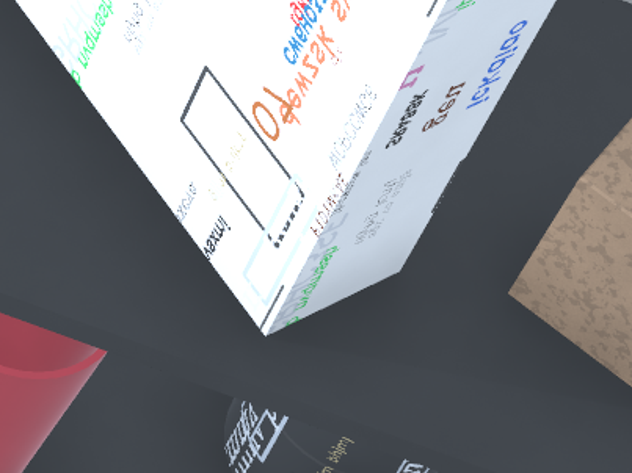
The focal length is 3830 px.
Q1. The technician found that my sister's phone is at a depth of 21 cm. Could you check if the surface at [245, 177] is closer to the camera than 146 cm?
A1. Yes

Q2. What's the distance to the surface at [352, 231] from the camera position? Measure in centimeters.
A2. About 121 cm

